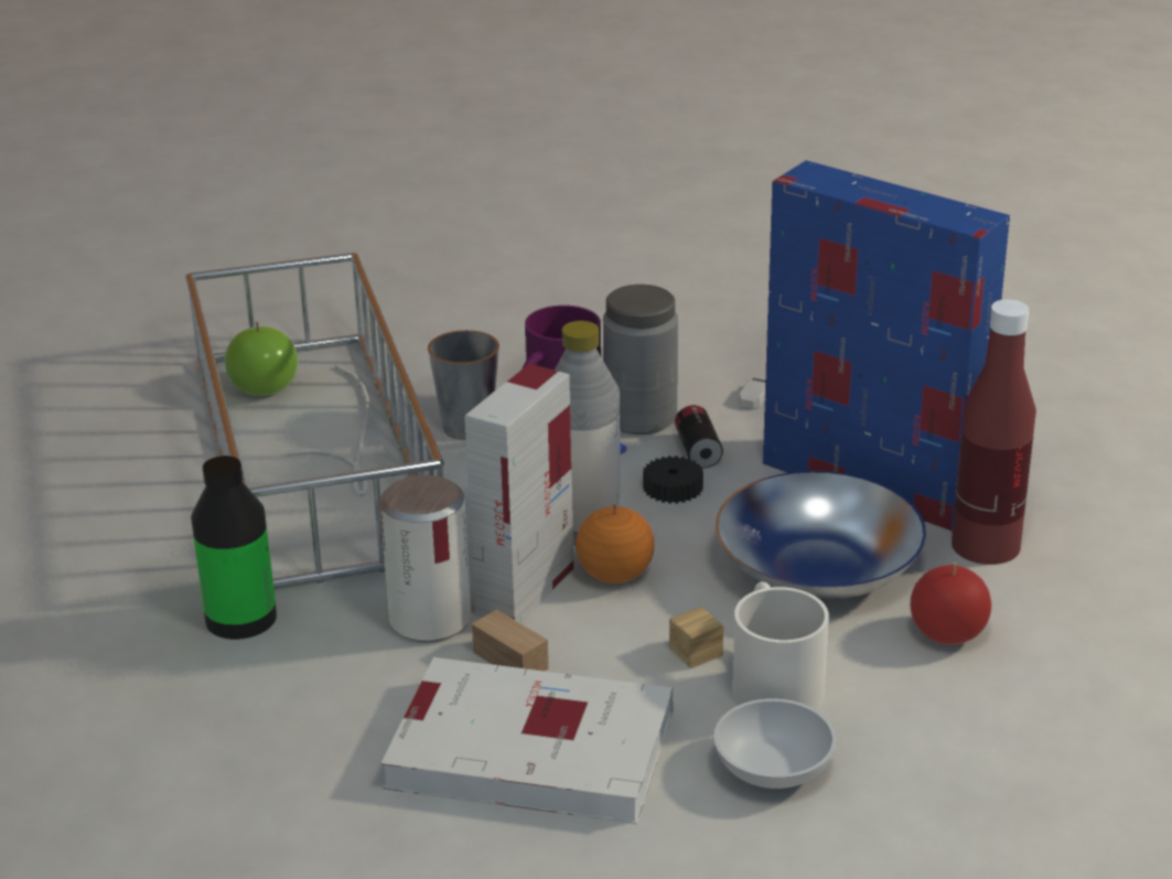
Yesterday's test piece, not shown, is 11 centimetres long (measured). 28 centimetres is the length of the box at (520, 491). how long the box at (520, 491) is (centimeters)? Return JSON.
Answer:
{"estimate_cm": 28}
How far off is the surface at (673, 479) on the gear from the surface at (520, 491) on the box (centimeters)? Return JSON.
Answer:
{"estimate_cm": 34}
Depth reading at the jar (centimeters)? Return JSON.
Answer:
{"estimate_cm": 258}
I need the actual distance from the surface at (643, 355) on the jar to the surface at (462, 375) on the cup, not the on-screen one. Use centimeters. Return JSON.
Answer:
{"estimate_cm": 23}
